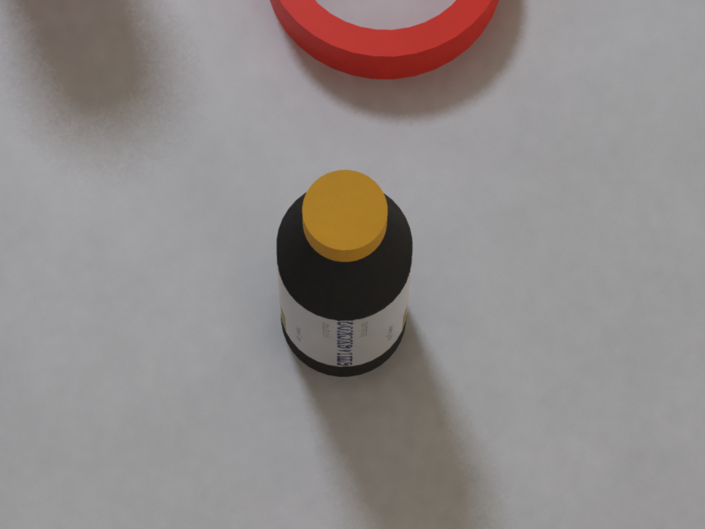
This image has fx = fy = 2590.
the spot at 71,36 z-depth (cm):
106.9
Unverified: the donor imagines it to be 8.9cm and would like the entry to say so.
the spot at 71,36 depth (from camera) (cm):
106.9
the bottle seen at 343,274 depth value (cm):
92.7
